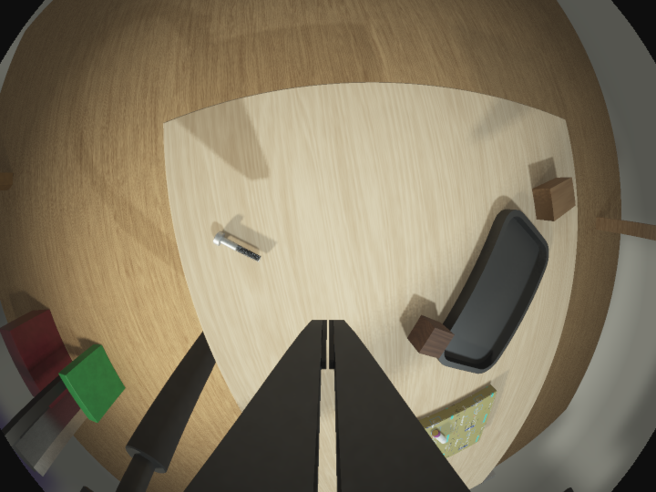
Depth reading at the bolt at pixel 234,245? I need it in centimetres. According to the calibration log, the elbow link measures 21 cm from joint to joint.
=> 17.1 cm
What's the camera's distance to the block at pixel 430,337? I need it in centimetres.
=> 18.2 cm
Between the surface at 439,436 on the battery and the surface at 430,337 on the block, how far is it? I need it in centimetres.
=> 19.6 cm
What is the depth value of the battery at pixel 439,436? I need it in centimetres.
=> 21.9 cm
